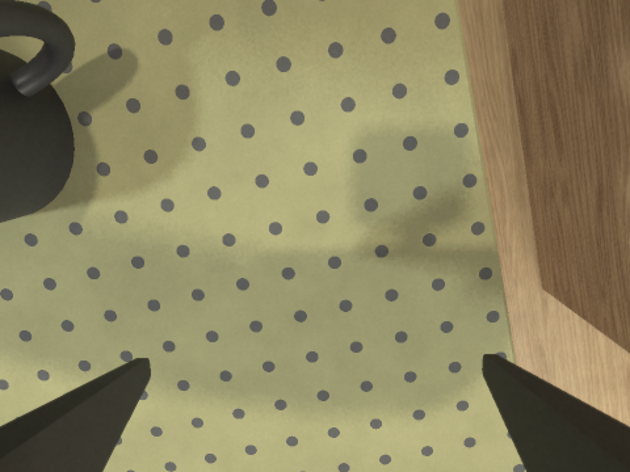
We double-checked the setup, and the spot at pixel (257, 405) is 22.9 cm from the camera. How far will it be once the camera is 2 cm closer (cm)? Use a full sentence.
That comes to 20.9 cm.
